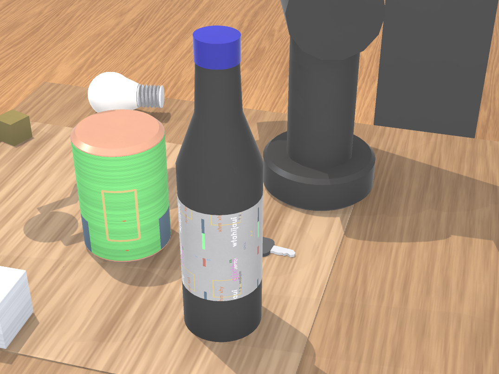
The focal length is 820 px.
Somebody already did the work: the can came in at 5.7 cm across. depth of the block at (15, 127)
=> About 66.4 cm.
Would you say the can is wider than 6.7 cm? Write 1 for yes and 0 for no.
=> 0
